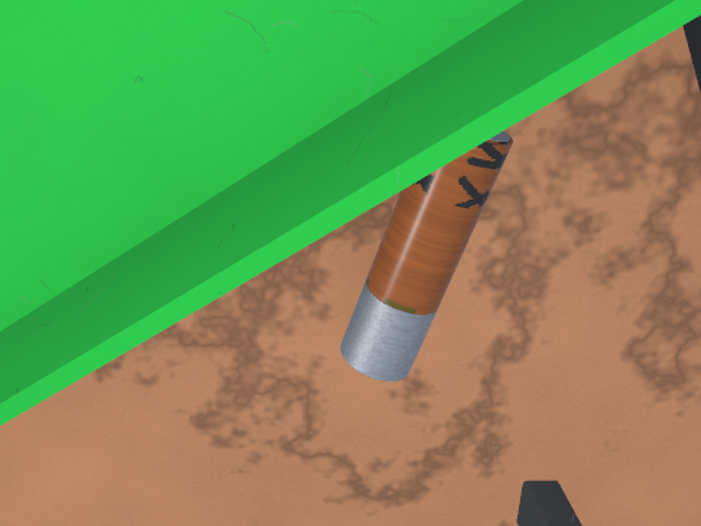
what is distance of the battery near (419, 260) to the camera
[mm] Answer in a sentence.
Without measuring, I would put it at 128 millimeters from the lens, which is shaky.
The depth of the battery near (419, 260) is 130 millimeters.
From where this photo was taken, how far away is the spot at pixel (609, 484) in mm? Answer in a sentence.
Measured from the camera, the spot at pixel (609, 484) is 180 millimeters away.
